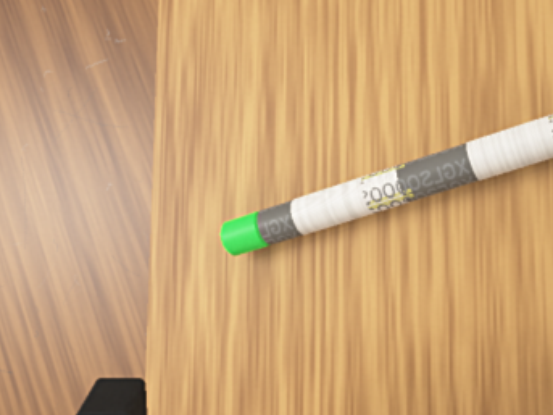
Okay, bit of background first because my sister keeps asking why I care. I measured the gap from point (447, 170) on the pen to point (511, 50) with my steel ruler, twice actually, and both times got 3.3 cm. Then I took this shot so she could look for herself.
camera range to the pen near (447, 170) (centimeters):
17.4
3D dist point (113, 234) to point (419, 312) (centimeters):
9.1
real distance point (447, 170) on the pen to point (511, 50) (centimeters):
3.3
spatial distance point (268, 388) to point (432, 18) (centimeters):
10.1
